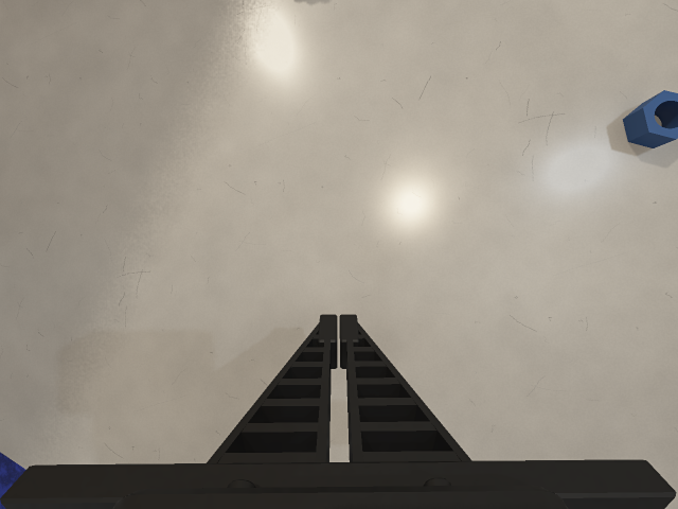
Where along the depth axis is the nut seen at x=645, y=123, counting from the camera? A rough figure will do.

About 12 cm from the camera.

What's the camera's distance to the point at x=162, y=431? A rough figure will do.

The point at x=162, y=431 sits about 15 cm away.

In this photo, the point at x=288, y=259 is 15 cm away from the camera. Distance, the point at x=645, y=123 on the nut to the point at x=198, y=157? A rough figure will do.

Straight line: 22 cm.

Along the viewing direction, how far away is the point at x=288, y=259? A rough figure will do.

15 cm.

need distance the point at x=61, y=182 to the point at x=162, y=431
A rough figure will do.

I get 16 cm.

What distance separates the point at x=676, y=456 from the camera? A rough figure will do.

13 cm.

